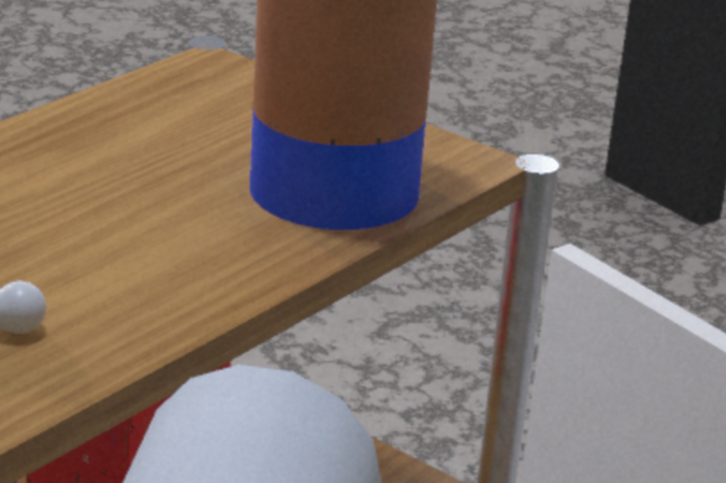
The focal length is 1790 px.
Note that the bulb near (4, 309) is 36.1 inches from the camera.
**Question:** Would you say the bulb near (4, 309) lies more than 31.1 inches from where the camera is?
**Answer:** Yes

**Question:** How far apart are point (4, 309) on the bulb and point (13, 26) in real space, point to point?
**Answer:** Straight line: 214.2 inches.

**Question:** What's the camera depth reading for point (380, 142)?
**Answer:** That's 41 inches.

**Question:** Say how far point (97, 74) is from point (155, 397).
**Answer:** I get 198.6 inches.

